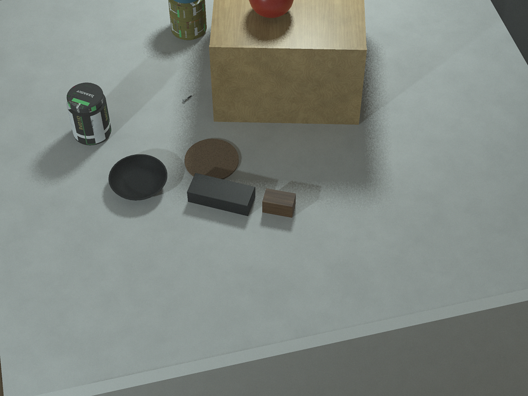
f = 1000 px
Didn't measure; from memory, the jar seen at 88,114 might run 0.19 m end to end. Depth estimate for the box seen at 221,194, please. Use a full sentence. Relative to the camera, the box seen at 221,194 sits at a depth of 1.8 m.
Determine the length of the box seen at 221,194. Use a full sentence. The overall length of the box seen at 221,194 works out to 0.12 m.
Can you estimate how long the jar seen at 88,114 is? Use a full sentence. The longest visible dimension of the jar seen at 88,114 is 0.12 m.
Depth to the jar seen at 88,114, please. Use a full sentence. The camera depth at the jar seen at 88,114 is 1.84 m.
